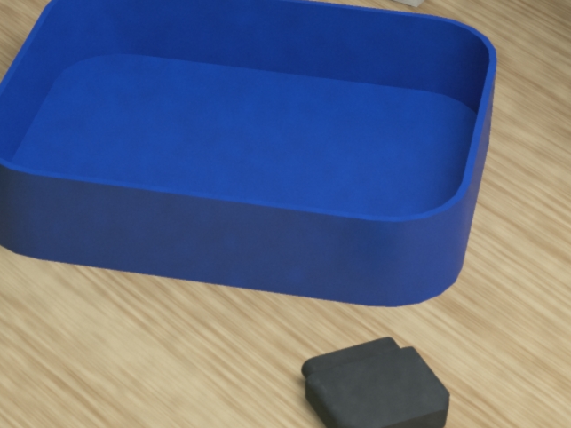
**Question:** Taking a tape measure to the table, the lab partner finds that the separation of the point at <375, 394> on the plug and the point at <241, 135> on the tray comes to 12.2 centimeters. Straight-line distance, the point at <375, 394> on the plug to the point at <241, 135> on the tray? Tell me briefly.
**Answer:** The answer is 12.2 centimeters.

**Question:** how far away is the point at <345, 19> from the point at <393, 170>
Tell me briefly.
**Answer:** Straight line: 5.2 centimeters.

